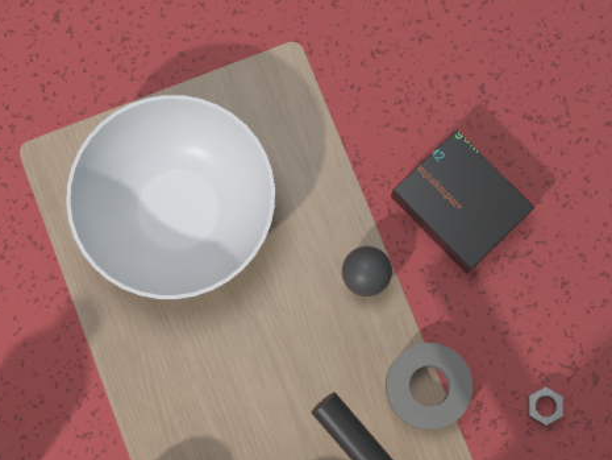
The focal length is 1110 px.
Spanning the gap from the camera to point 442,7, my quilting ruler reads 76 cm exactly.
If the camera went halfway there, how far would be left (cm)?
38 cm

